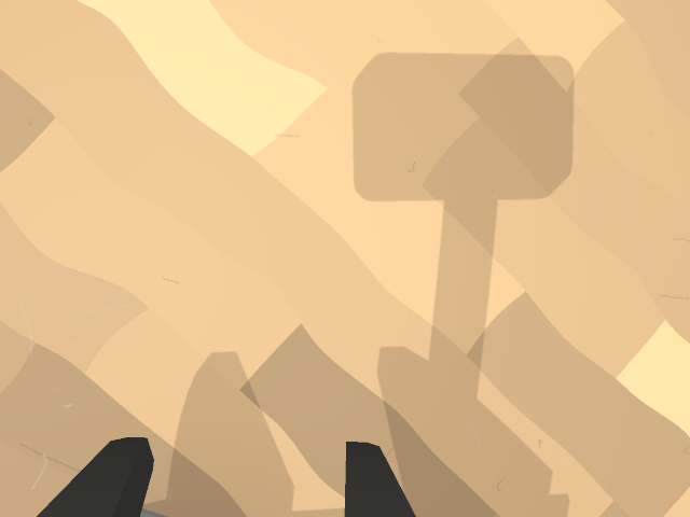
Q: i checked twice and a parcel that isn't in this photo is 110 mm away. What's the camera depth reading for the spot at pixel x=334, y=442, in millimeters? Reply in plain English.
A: Its depth is about 165 mm.
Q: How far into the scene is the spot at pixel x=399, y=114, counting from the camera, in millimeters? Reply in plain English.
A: It's 158 mm away.
